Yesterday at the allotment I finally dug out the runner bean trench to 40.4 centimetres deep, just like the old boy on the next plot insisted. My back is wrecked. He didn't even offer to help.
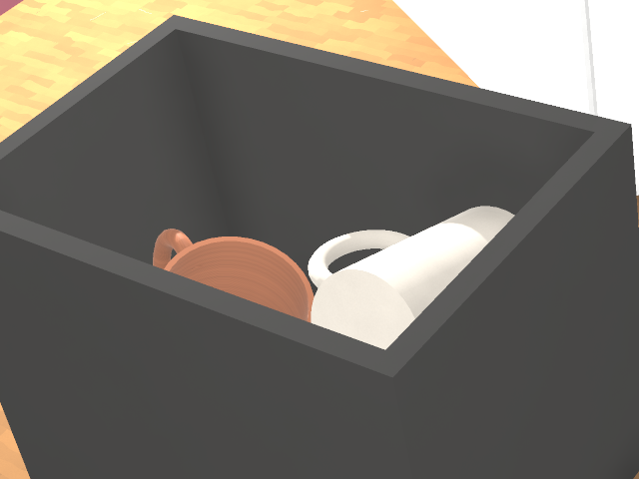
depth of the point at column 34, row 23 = 145.3 centimetres
